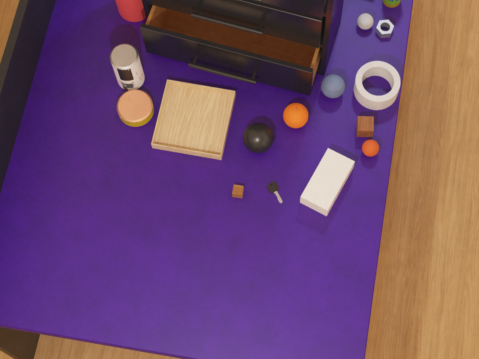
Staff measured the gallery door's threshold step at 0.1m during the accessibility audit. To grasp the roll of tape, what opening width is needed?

0.1m

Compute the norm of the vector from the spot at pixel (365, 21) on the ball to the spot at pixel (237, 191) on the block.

0.5m

